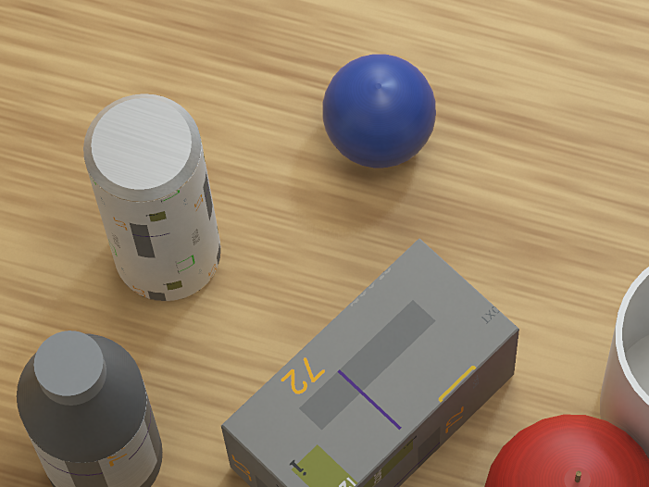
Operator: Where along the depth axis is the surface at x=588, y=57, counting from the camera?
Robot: 50.7 in
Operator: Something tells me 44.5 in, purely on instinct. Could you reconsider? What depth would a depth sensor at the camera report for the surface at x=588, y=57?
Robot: 50.7 in
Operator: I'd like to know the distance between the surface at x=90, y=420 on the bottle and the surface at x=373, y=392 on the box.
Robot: 5.3 in
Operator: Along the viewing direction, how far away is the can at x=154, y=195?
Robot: 44.2 in
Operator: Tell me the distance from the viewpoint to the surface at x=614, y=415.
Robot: 46.2 in
